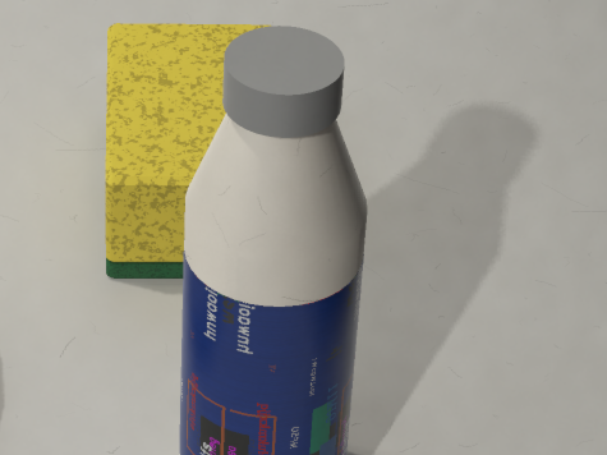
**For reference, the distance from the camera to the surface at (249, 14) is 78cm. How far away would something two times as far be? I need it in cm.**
156cm.

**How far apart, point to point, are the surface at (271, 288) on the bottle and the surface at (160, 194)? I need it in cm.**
About 12.3cm.

